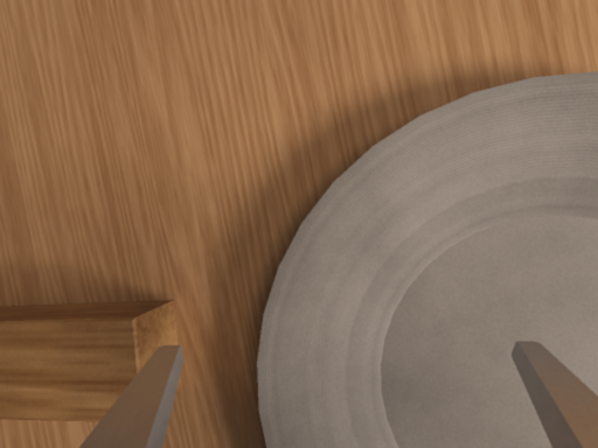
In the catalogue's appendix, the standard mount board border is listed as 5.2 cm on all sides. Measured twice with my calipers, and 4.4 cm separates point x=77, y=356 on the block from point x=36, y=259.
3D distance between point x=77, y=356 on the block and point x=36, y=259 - 4.4 cm
